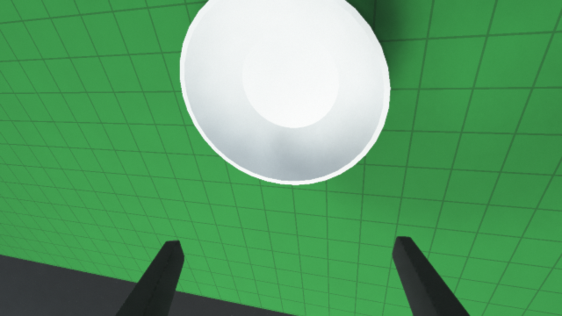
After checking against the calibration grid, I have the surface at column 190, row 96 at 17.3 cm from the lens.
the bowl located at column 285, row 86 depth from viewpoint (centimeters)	18.3
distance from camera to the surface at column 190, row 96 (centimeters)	17.3
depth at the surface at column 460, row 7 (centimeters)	14.1
